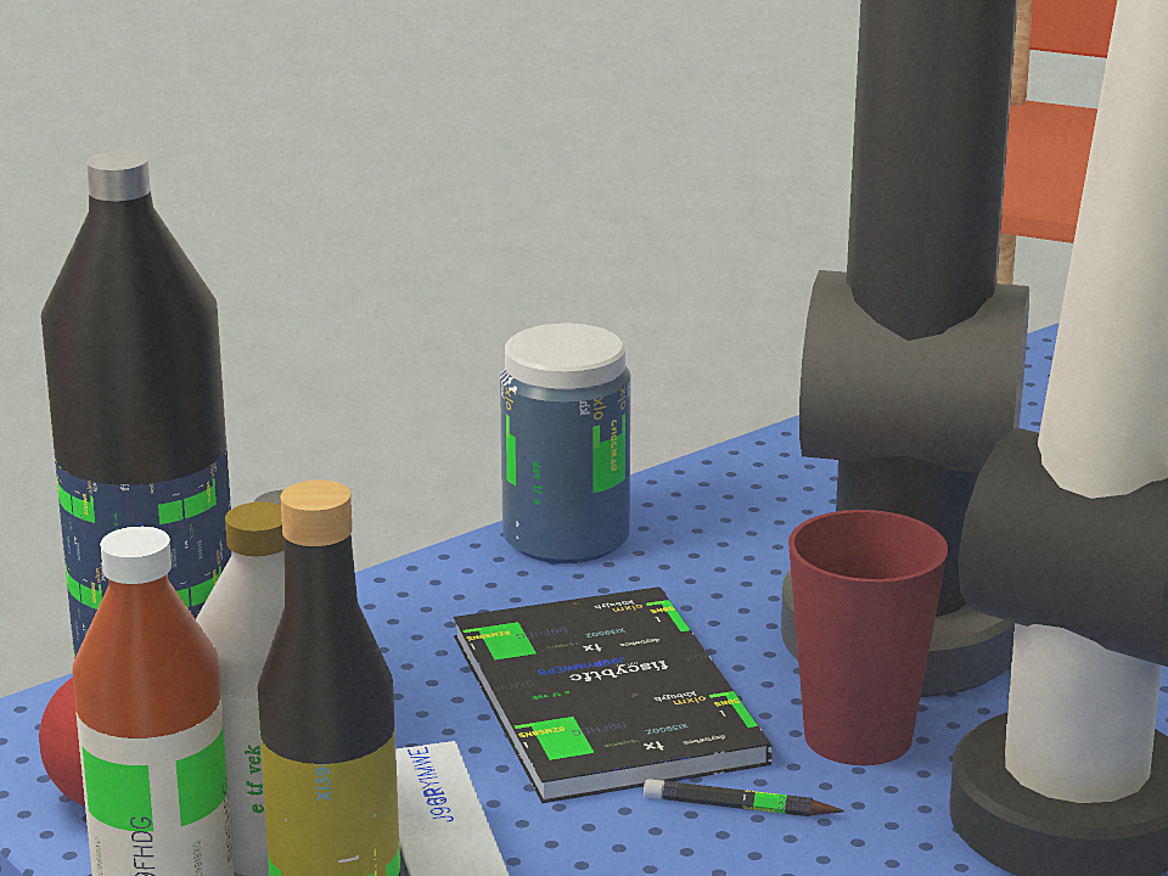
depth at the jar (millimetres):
1484
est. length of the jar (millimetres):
143
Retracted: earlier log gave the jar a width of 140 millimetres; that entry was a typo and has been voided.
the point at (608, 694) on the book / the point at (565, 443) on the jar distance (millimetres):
187
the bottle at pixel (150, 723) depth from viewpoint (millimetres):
1110
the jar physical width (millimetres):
76
